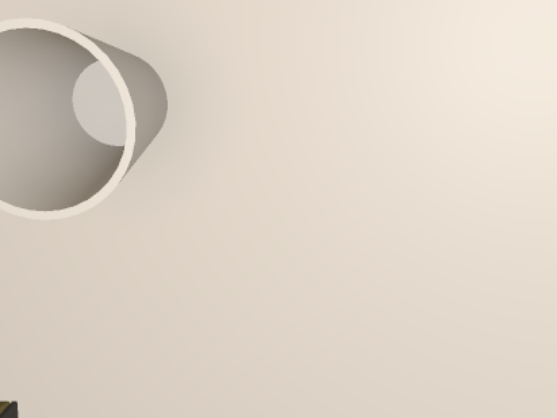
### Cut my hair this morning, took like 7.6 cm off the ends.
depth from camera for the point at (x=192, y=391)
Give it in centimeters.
33.4 cm.

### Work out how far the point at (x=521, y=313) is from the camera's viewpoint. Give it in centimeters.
31.4 cm.

